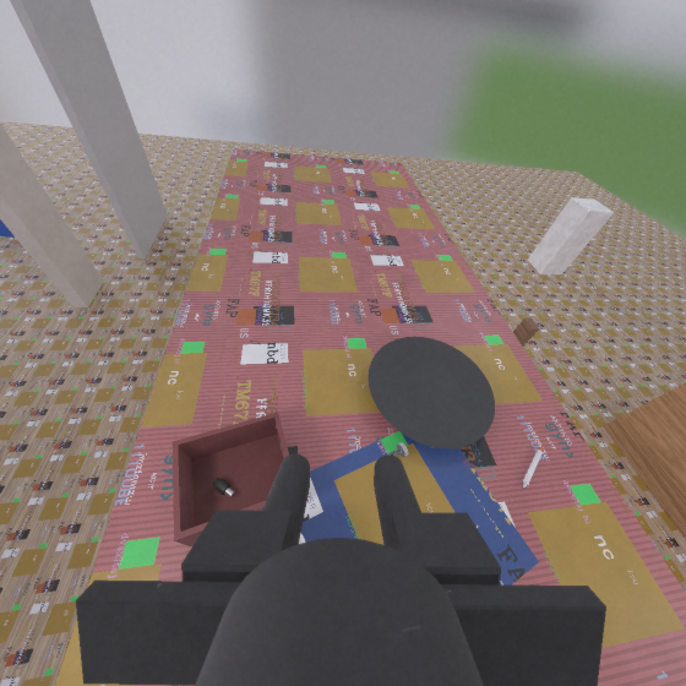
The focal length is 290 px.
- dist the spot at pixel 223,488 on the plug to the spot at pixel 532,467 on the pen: 20.9 inches
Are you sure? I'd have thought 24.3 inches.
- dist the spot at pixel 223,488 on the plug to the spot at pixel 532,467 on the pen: 20.9 inches
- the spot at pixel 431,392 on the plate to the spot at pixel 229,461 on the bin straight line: 16 inches
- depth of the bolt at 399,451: 19.8 inches
